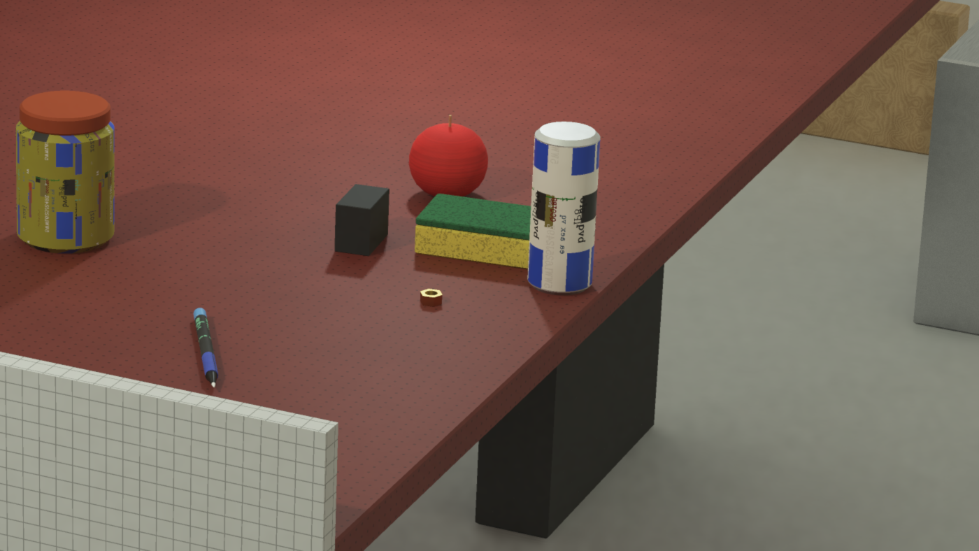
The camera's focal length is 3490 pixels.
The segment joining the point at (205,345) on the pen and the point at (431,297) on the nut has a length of 0.7 feet.
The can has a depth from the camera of 9.2 feet.
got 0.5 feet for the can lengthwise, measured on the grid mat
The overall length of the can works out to 0.5 feet.
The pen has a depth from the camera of 9.6 feet.
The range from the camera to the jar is 10.1 feet.
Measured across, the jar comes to 0.3 feet.
